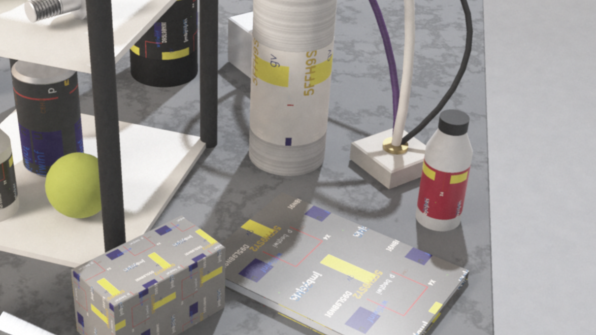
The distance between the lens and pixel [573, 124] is 300.7cm.
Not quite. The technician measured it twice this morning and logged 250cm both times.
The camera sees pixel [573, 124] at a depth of 250cm.
